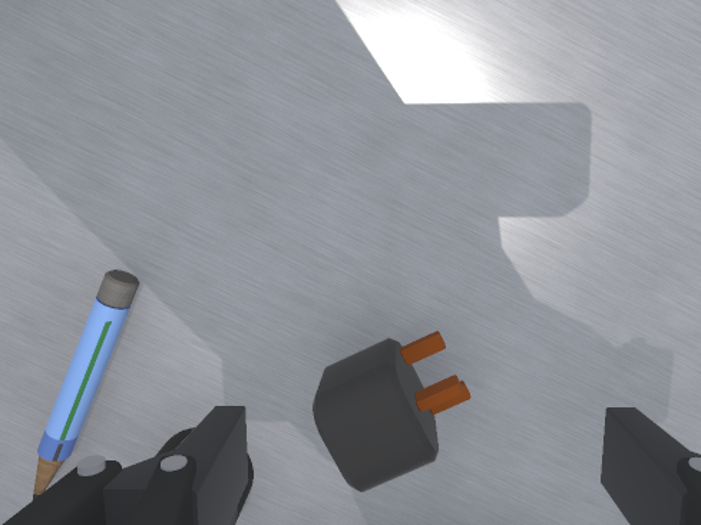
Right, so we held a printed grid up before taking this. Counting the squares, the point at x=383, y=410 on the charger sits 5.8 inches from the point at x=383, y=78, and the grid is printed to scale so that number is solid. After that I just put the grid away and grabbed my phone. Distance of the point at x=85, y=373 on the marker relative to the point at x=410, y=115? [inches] 7.9
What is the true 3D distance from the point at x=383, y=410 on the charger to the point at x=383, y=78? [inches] 5.8
